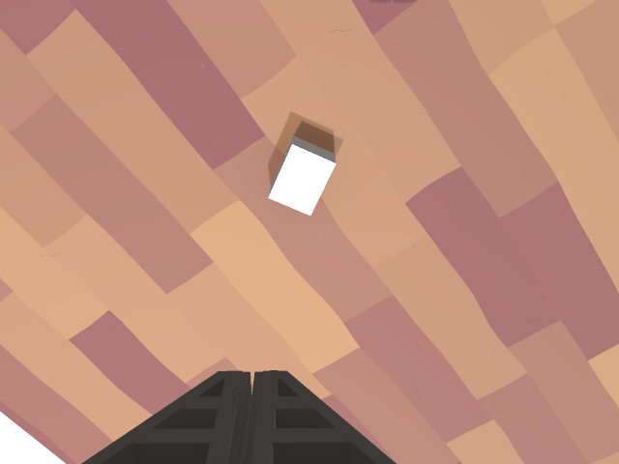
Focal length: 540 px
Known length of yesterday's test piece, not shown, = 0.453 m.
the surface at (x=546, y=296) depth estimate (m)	0.267
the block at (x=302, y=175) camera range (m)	0.227
